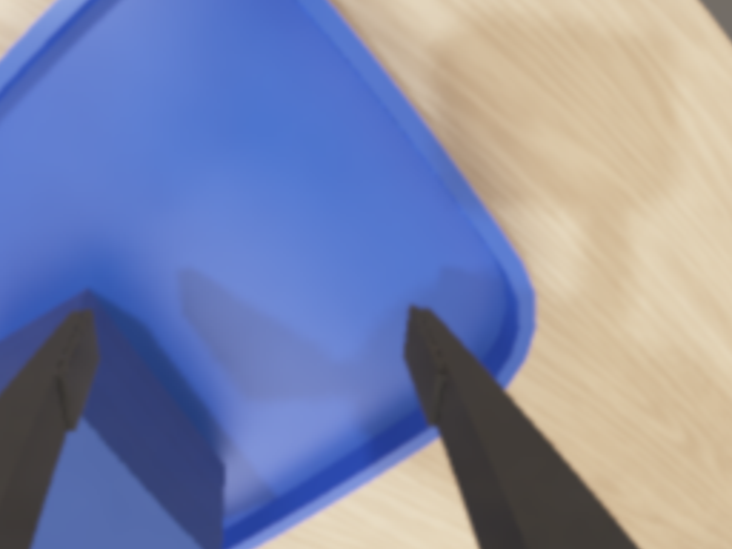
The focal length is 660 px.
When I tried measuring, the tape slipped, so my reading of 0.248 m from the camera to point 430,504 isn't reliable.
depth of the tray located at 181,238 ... 0.174 m
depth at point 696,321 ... 0.218 m
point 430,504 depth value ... 0.234 m
